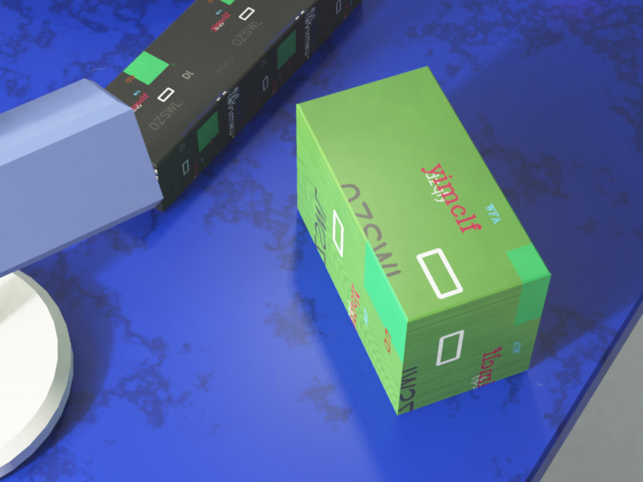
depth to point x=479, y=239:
0.58m.
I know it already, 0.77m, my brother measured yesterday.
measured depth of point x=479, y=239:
0.77m.
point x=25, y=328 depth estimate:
0.827m.
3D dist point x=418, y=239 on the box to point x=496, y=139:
0.196m.
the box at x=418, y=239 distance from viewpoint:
0.77m.
